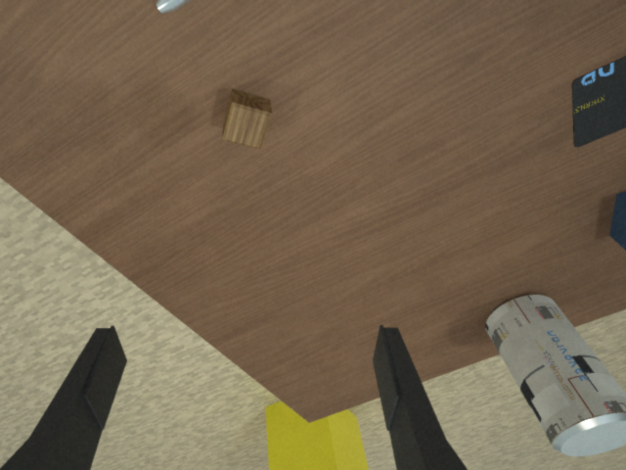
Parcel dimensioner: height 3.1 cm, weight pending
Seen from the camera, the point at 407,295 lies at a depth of 39 cm.
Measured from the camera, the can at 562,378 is 34.6 cm away.
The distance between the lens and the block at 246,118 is 23.5 cm.
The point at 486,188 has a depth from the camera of 32.4 cm.
